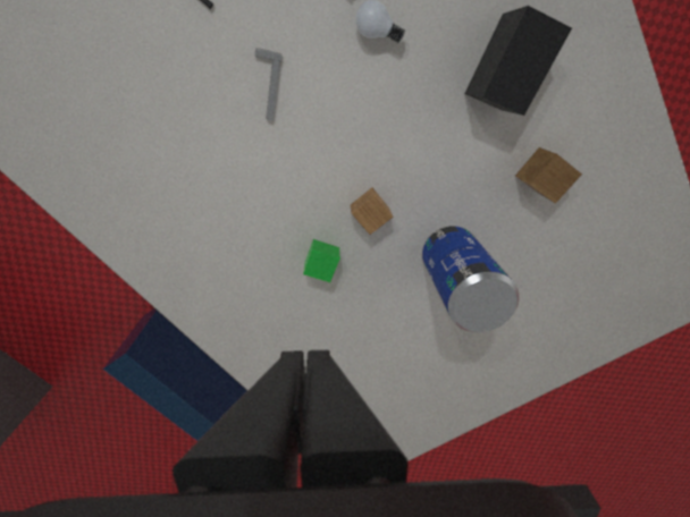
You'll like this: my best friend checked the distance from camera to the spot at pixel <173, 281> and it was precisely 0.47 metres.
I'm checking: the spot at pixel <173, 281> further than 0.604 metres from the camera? no
